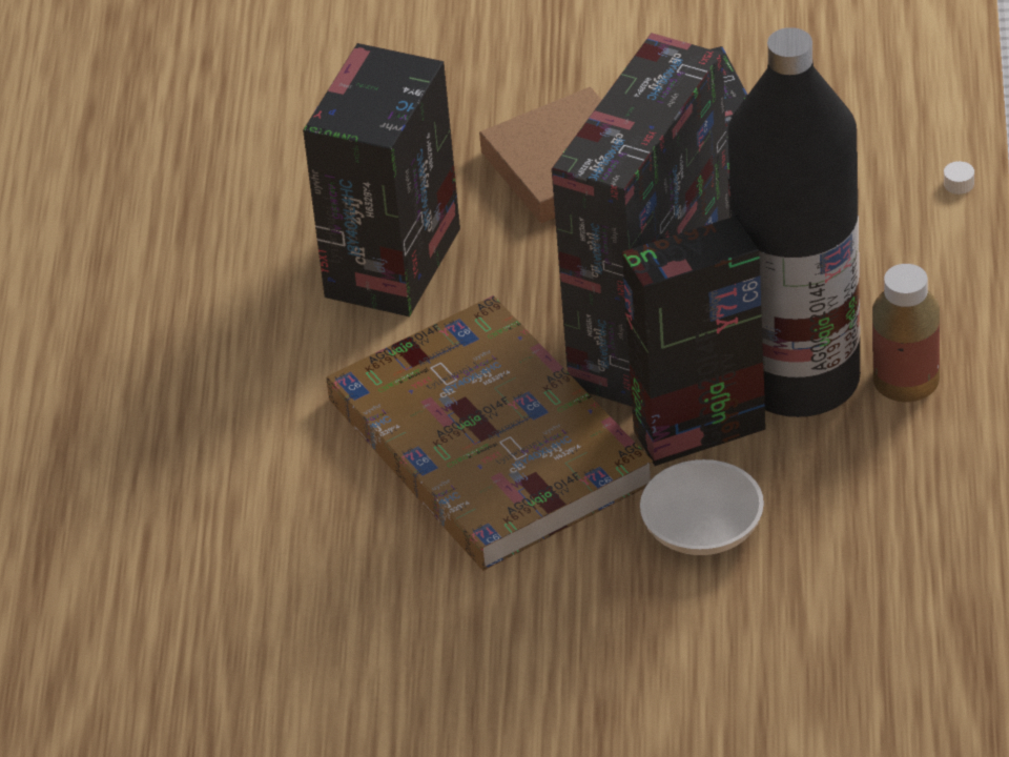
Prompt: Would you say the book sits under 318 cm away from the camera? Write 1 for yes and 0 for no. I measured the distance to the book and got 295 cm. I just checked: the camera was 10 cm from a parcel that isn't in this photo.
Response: 1

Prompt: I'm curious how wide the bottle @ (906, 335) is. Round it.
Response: 4 cm

